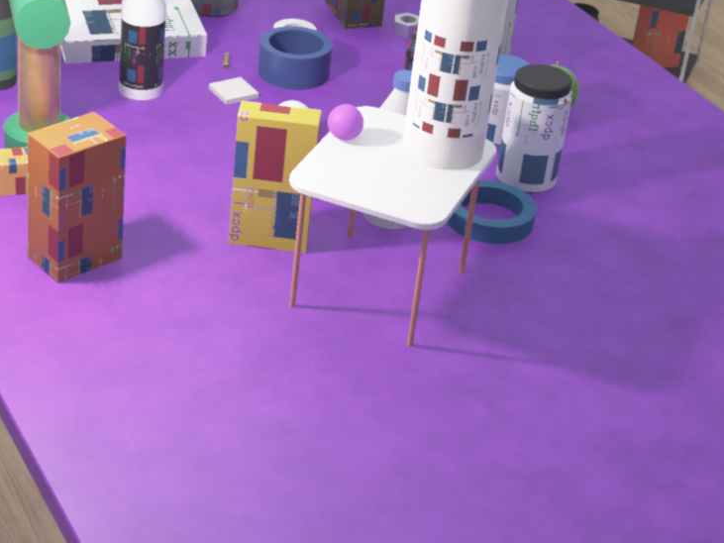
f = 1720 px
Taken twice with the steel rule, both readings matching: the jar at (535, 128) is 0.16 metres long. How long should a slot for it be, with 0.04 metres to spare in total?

0.2 metres

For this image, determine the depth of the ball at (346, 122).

1.9 metres

